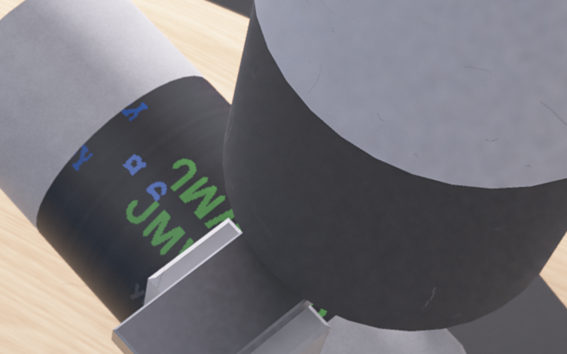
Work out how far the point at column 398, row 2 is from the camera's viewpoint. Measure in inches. 9.2 inches
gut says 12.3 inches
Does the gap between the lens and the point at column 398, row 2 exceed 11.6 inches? No
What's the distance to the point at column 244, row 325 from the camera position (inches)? 12.6 inches
